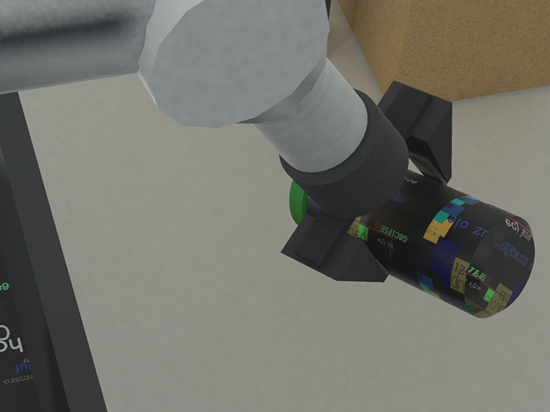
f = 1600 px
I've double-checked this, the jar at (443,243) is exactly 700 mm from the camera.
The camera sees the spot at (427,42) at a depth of 1789 mm.
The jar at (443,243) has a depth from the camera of 700 mm.
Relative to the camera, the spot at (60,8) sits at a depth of 536 mm.
